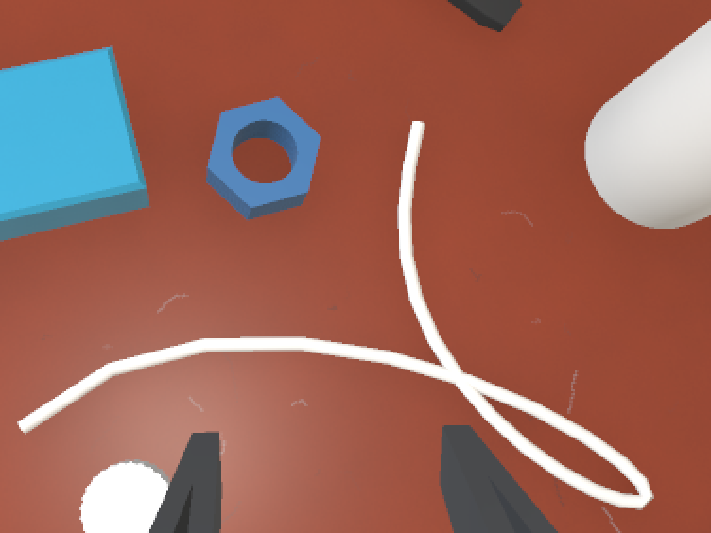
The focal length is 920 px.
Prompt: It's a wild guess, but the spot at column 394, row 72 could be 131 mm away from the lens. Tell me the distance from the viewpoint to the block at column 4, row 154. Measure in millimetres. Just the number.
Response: 208

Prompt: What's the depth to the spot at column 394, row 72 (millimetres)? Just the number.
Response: 252

